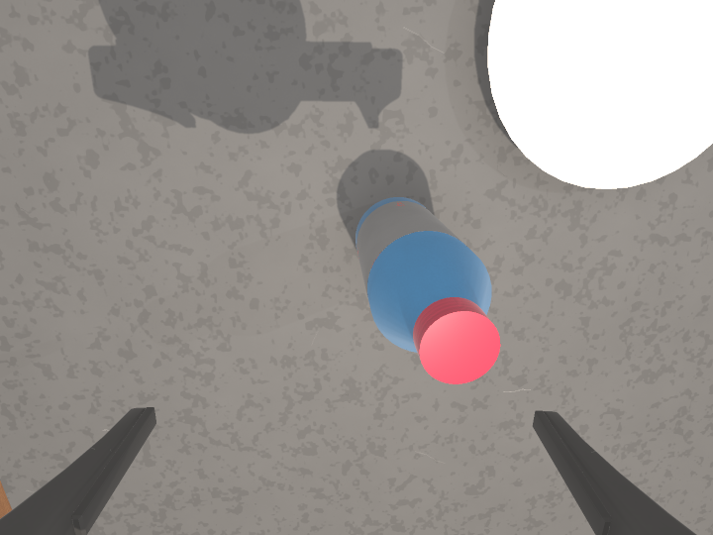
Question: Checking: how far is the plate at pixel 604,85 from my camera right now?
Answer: 286 mm.

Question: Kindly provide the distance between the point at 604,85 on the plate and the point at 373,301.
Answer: 213 mm.

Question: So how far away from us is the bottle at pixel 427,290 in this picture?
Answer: 182 mm.

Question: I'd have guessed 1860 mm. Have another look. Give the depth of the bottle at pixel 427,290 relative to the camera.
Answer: 182 mm.

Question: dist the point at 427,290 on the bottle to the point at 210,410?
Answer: 239 mm.

